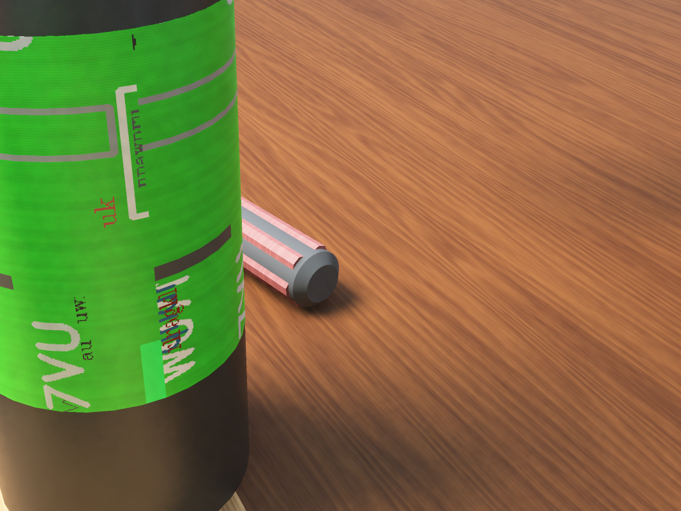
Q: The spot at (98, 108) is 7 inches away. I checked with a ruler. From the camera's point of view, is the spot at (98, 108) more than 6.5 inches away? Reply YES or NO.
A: YES.
